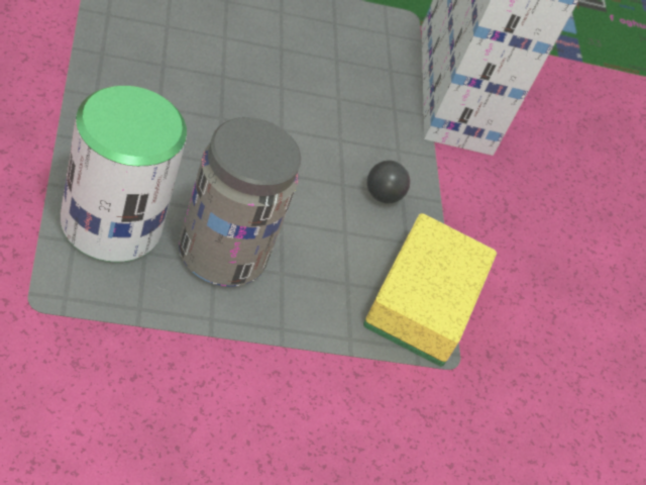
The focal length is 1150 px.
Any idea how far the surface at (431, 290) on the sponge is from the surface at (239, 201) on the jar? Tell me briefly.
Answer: Around 0.168 metres, point to point.
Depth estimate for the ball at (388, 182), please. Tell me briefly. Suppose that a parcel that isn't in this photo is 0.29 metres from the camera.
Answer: Depth: 0.915 metres.
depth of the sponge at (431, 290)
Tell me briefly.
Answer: 0.846 metres.
